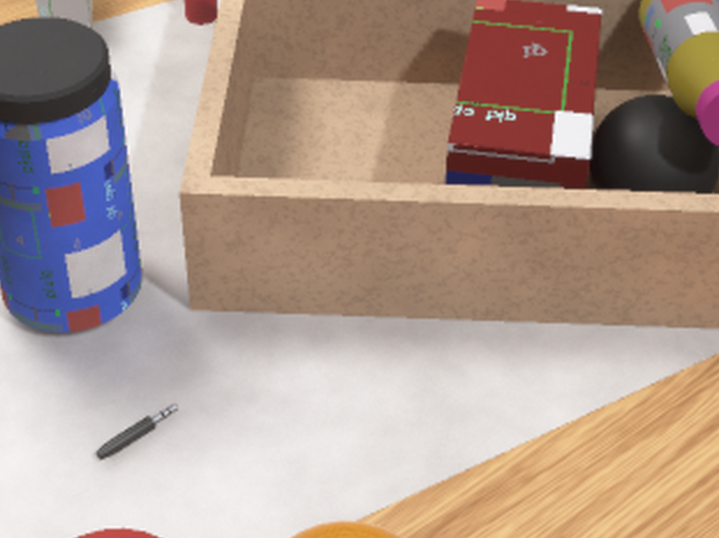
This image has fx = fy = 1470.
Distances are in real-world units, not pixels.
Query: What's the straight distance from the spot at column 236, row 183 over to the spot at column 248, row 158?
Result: A string stretched from the spot at column 236, row 183 to the spot at column 248, row 158 would measure 128 mm.
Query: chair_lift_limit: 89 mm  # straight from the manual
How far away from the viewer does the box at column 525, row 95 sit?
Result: The depth at the box at column 525, row 95 is 704 mm.
